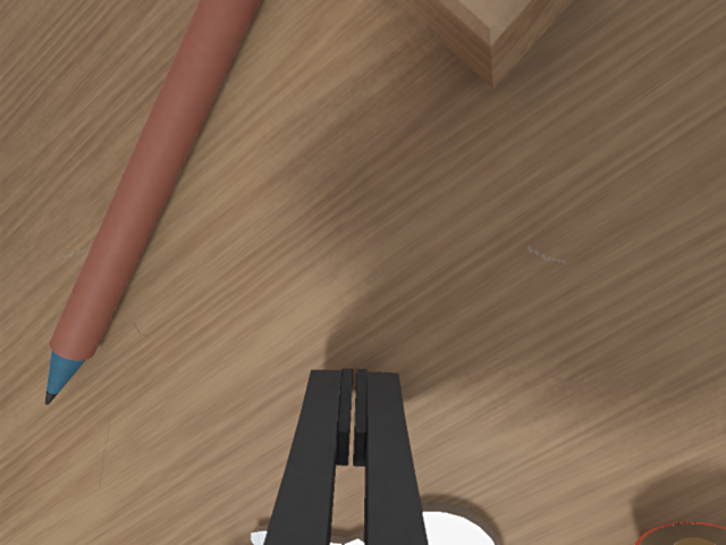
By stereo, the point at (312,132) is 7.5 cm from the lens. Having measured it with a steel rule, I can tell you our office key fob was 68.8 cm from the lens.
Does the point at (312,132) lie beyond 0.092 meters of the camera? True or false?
false
